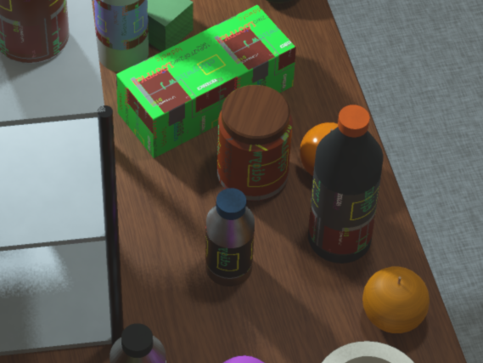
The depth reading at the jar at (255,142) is 178 cm.
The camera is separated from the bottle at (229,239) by 173 cm.
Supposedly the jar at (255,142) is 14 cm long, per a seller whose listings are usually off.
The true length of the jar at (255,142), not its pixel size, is 13 cm.
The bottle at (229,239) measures 5 cm across.
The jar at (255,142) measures 8 cm across.
